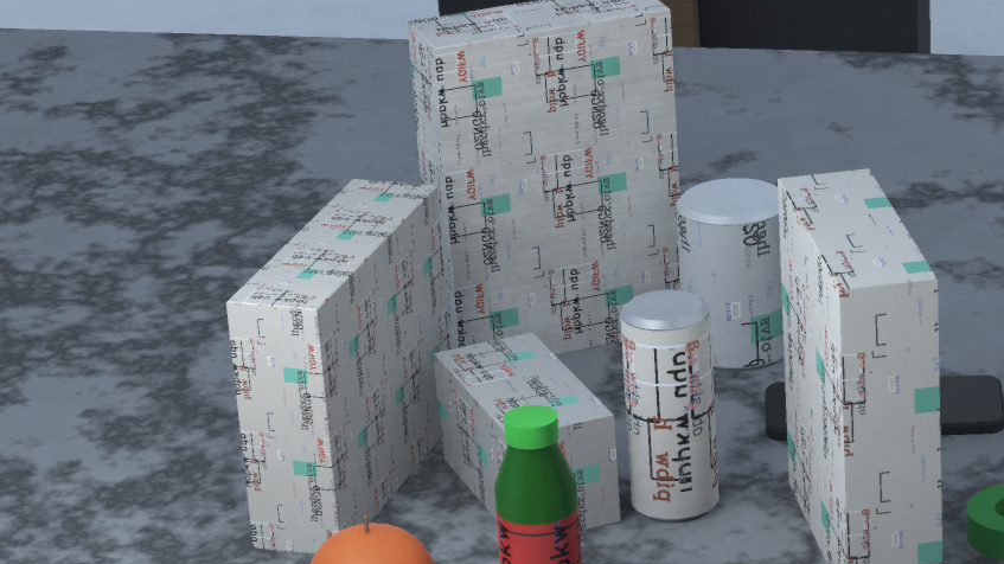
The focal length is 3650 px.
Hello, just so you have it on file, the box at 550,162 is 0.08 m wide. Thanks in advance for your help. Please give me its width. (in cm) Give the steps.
Actual size = 8.0 cm (as stated)
No estimate is needed, so the answer is 8.0 cm.
